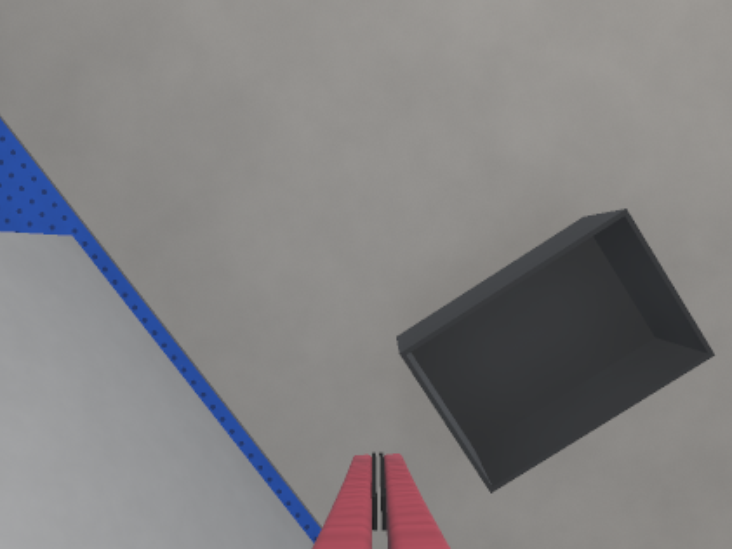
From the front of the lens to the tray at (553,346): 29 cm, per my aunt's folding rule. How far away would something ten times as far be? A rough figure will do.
290 cm.
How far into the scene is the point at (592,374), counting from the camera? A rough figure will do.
29 cm.
